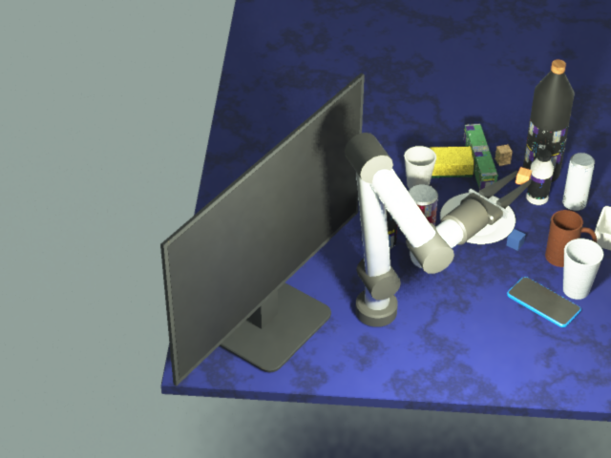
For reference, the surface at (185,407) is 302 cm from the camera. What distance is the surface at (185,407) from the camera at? 302 cm.
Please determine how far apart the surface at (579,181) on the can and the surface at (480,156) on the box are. Approximately 19 cm.
